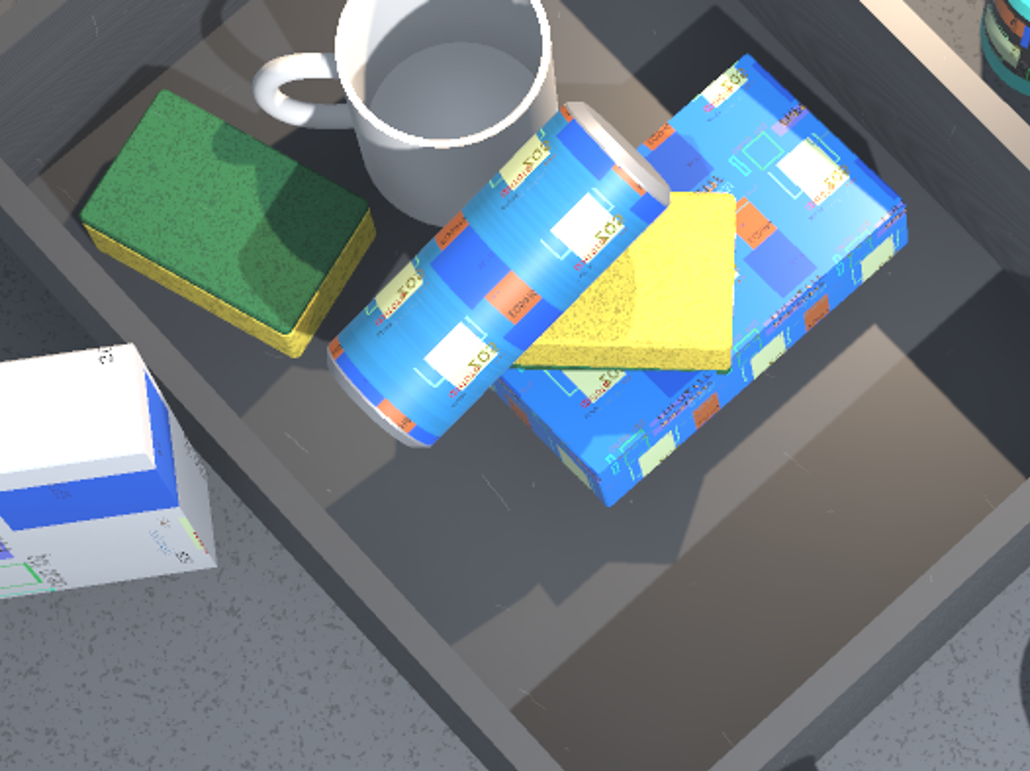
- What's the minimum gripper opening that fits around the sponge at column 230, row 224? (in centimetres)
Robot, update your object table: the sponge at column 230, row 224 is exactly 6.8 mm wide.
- 6.8 mm can't be right. It looks like about 6.8 cm.
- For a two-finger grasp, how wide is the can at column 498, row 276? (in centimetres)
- roughly 5.2 cm
